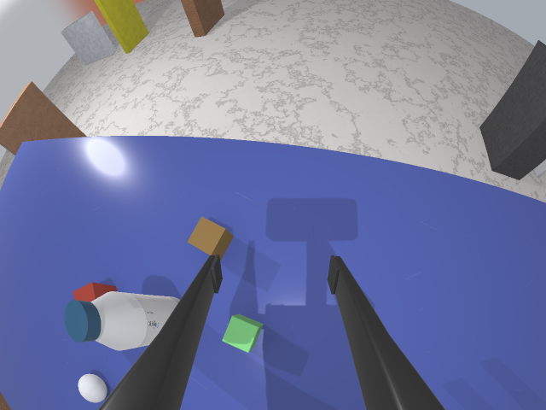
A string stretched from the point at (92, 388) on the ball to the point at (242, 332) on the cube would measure 9.2 inches.
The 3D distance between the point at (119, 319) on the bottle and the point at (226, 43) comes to 80.4 inches.
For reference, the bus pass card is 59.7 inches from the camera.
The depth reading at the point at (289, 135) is 44.5 inches.
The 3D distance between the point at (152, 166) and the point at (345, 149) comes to 37 inches.
